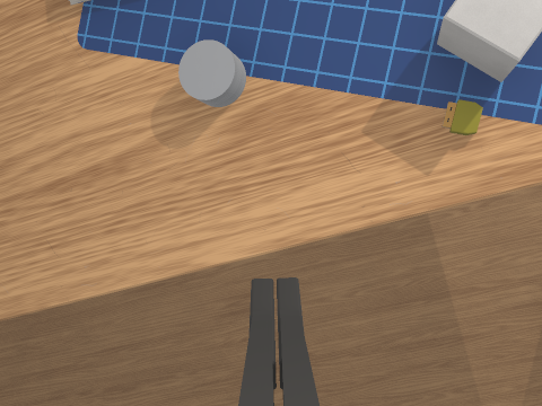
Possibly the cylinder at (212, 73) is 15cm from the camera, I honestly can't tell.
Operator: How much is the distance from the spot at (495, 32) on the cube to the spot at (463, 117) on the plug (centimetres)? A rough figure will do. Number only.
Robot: 7
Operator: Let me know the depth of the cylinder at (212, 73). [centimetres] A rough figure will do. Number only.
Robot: 38
